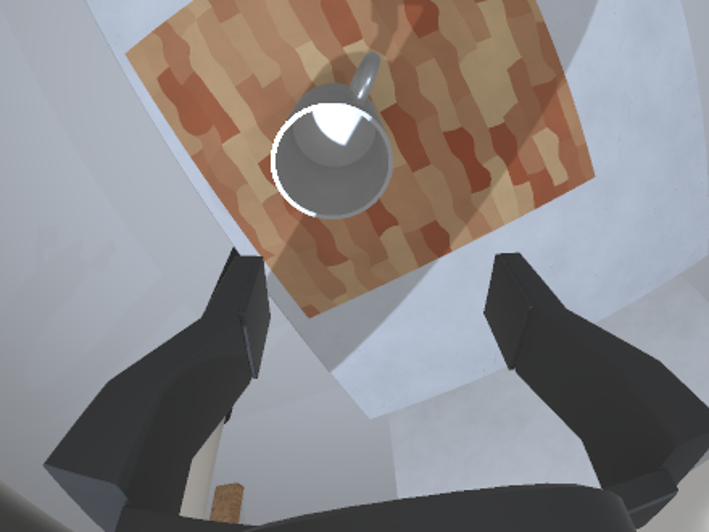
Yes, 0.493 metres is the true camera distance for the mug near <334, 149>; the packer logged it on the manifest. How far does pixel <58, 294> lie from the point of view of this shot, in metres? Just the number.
1.936

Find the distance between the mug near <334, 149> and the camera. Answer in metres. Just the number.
0.493

